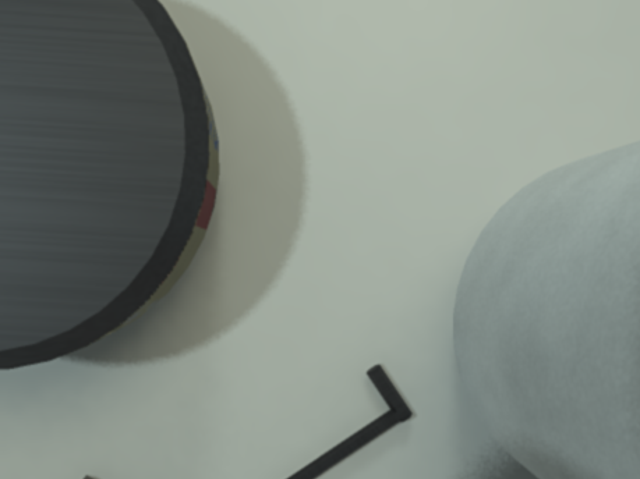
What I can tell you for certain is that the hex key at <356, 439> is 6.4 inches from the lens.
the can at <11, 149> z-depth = 5 inches
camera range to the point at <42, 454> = 6.3 inches
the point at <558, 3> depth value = 6.7 inches
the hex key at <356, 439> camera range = 6.4 inches
